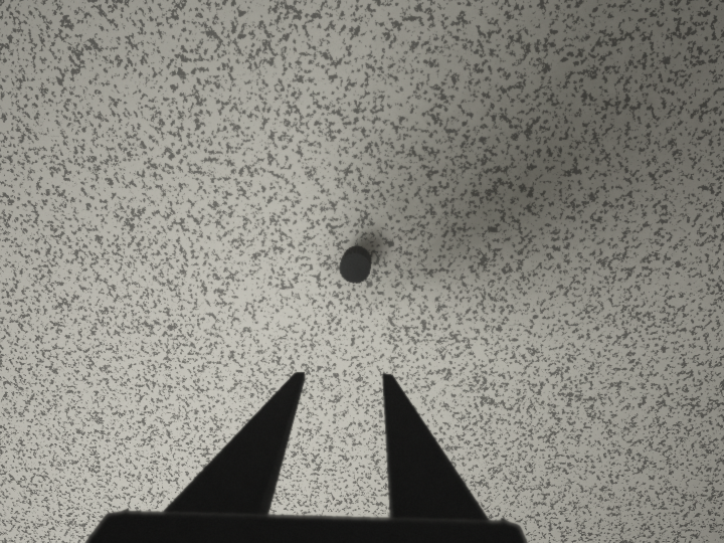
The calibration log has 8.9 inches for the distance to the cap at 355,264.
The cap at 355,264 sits 8.9 inches from the camera.
